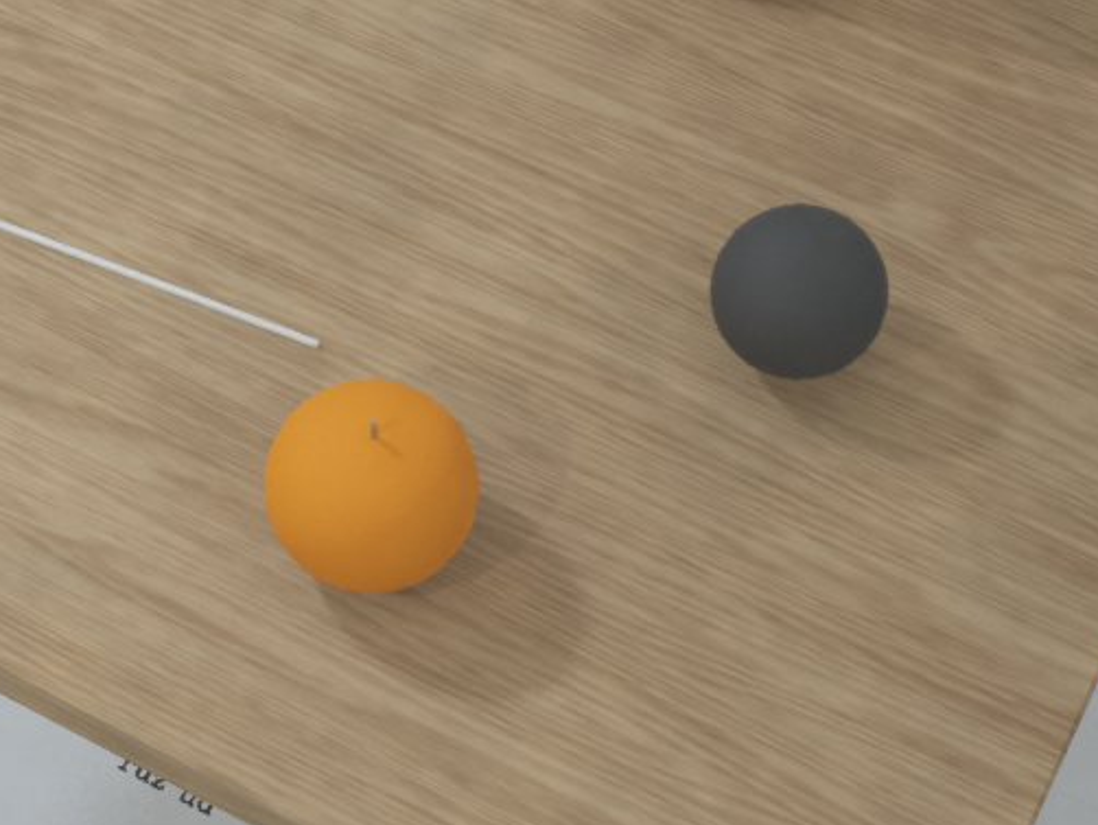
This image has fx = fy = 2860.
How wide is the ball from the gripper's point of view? 65 millimetres
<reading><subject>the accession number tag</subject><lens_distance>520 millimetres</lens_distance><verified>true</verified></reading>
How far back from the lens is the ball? 1051 millimetres
